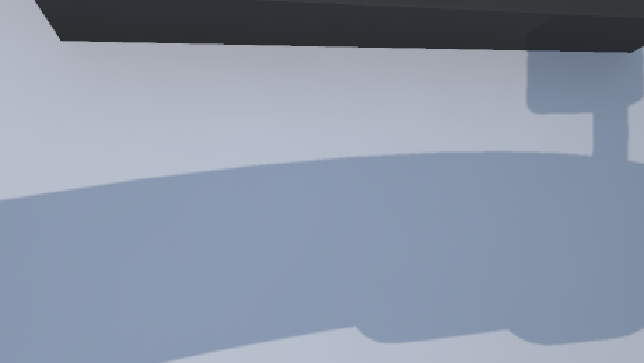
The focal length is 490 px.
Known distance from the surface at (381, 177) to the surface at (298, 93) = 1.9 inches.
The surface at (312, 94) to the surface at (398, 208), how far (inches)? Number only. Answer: 2.3
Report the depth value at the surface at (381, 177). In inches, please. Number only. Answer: 7.9
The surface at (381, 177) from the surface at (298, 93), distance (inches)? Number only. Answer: 1.9
